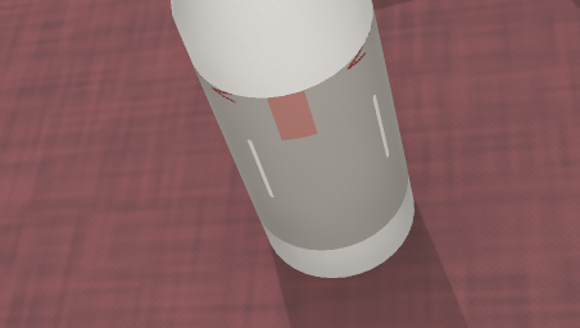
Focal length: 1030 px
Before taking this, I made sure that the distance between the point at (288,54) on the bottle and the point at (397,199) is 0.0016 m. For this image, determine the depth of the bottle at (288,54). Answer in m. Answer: 0.211 m or so.
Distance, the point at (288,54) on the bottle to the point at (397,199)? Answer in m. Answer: I think there's been a mix-up: it looks like 0.074 m, not 0.0016 m.
